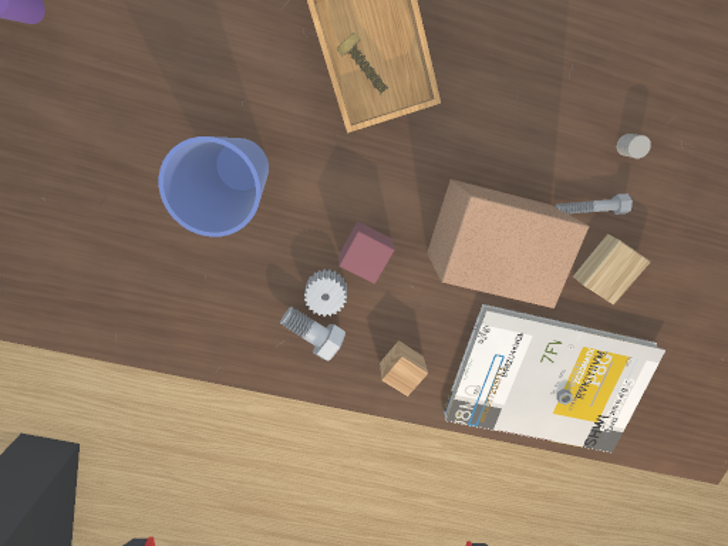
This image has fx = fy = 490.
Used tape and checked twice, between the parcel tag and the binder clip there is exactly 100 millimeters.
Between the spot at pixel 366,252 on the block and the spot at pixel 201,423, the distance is 1256 millimeters.
